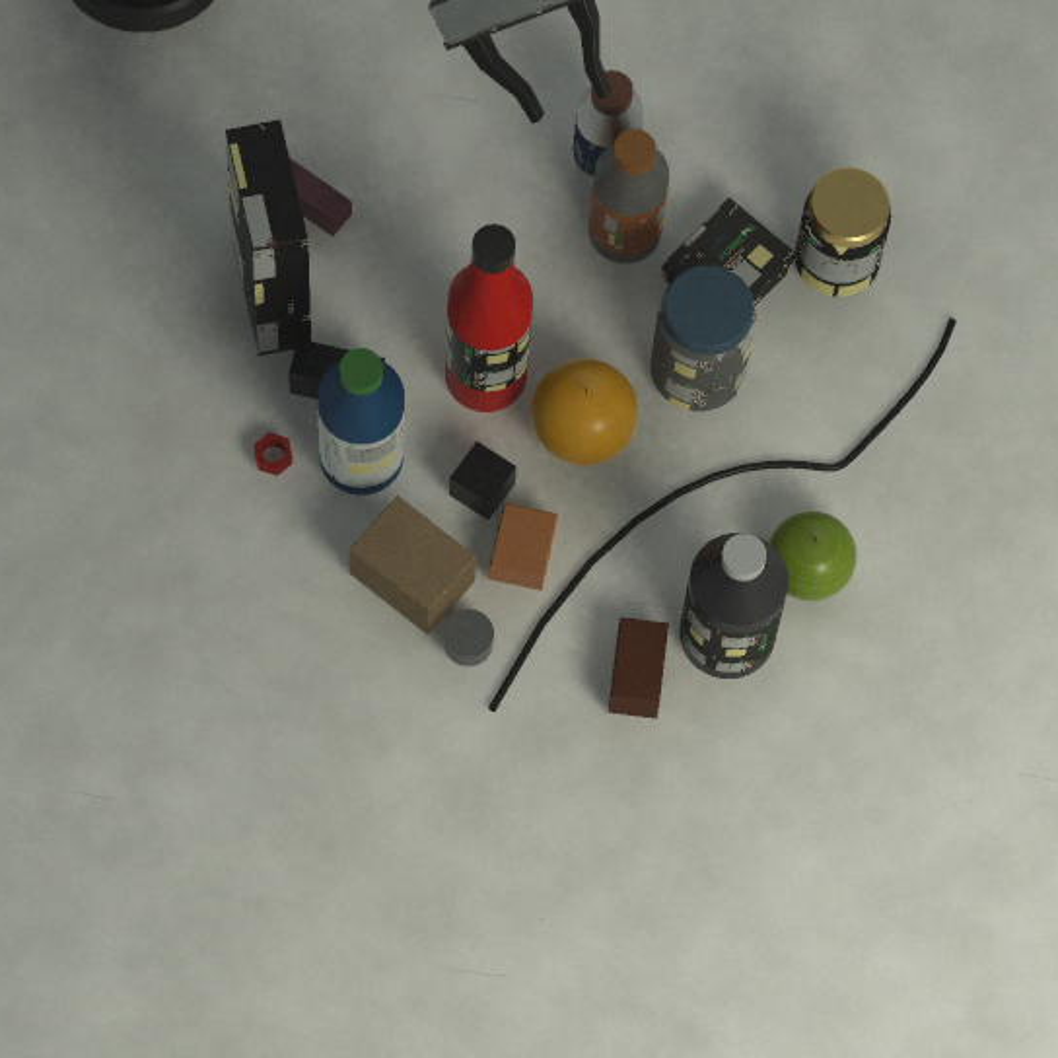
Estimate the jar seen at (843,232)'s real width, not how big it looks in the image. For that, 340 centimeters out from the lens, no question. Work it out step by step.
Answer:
Distance ≈ 340.0 cm (from the question)
Edge pixels: (802, 221), (885, 242)
Size in the image = √((885 − 802)² + (242 − 221)²) = 86 px
Focal length ≈ 4720 px
True size = distance × size in the image ÷ focal length = 340.0 × 86 ÷ 4720 = 6.2 cm
